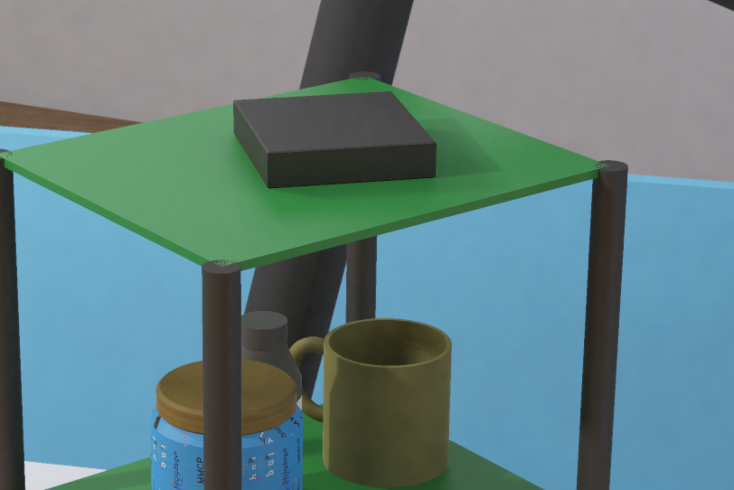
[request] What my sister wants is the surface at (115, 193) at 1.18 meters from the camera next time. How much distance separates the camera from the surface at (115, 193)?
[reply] 1.31 meters
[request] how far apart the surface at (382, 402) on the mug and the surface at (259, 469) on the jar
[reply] 0.15 meters
